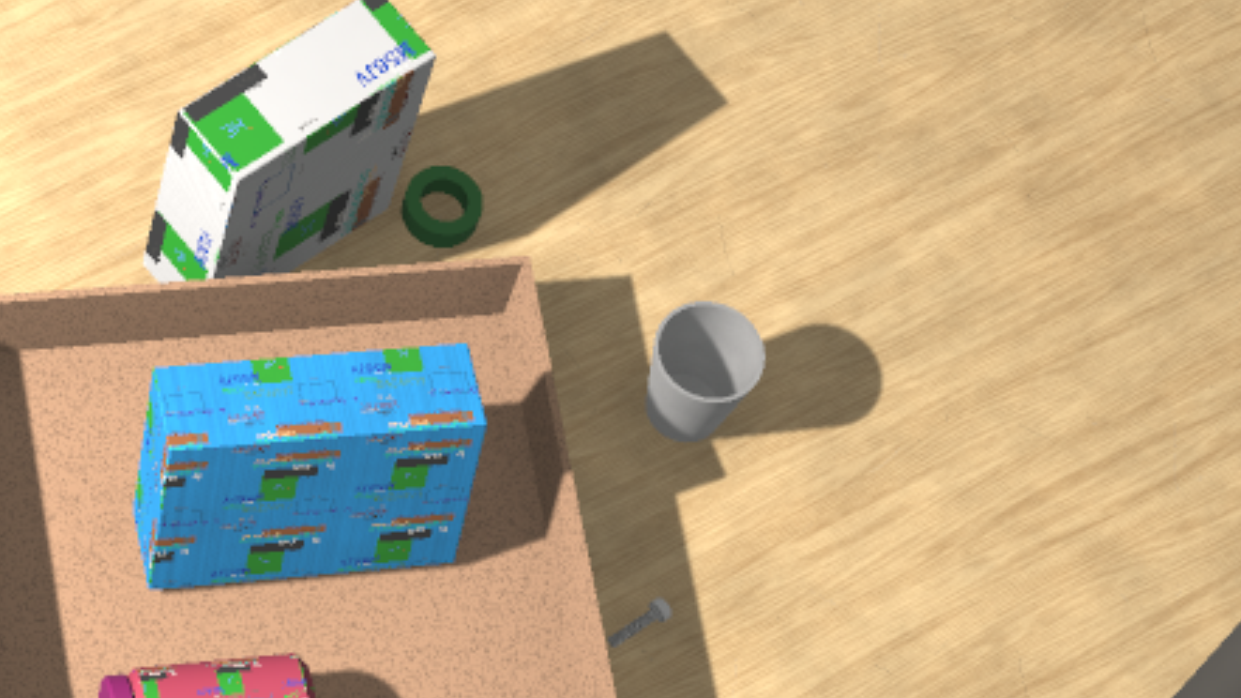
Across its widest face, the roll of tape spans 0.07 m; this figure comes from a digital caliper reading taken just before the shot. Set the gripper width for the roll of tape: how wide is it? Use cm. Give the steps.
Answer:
True size = 7.0 cm (given)
Answer: 7.0 cm
